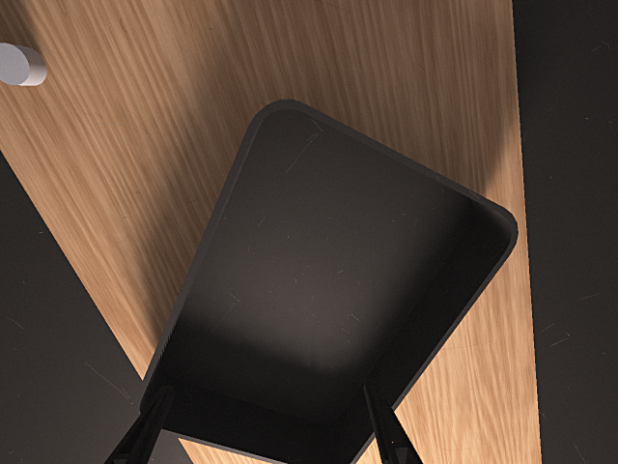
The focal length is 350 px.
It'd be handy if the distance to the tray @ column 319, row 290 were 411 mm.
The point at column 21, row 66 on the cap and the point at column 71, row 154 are 45 mm apart.
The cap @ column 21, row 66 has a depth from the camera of 166 mm.
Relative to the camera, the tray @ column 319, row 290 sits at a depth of 232 mm.
